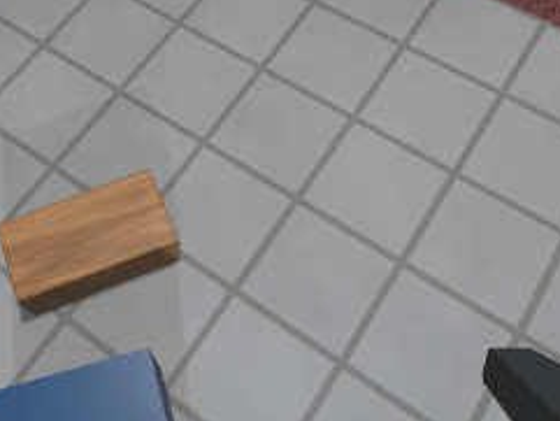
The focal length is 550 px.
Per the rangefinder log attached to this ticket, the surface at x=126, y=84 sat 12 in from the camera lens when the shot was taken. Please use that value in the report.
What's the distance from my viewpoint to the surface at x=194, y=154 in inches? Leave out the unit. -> 11.6
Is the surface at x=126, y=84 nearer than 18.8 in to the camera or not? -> Yes.
